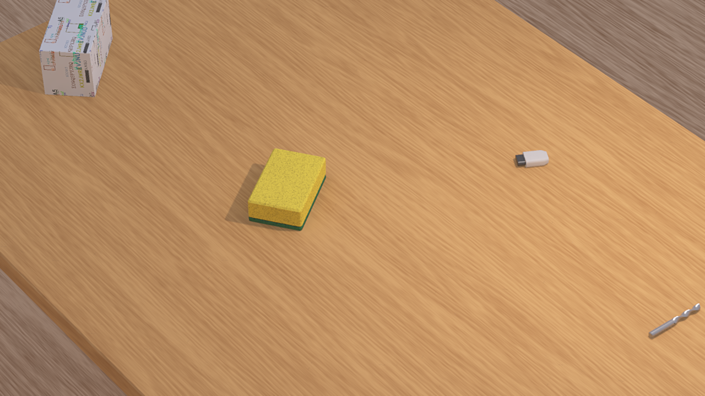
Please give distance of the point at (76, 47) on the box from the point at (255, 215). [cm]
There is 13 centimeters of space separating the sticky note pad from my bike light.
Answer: 35 centimeters.
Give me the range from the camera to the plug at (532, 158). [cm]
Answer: 239 centimeters.
